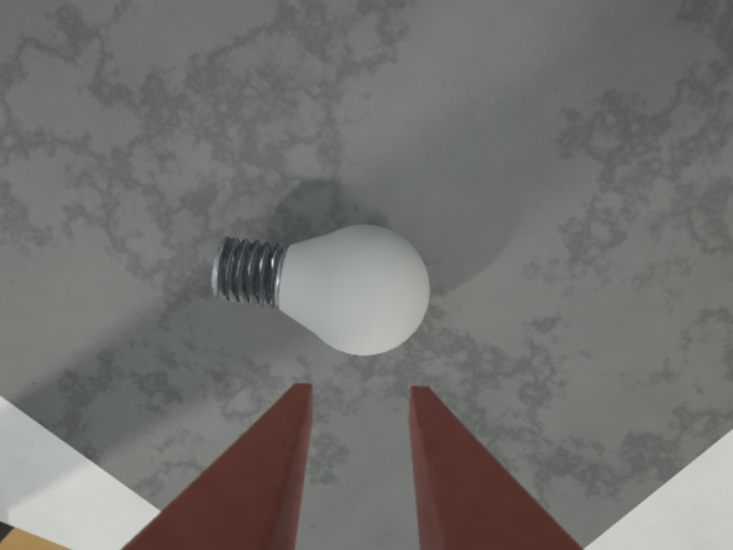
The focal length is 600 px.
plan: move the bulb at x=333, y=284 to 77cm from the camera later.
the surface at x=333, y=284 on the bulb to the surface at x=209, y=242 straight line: 8cm
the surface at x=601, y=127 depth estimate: 23cm
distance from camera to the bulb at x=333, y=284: 21cm
